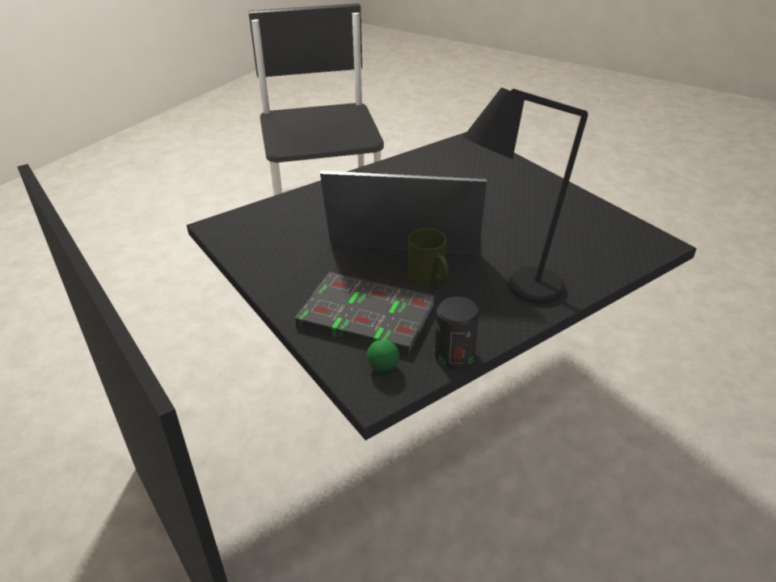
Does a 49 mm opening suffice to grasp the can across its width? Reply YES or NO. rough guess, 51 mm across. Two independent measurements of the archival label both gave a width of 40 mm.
NO.

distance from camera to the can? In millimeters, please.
1118 mm.

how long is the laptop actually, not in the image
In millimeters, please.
328 mm.

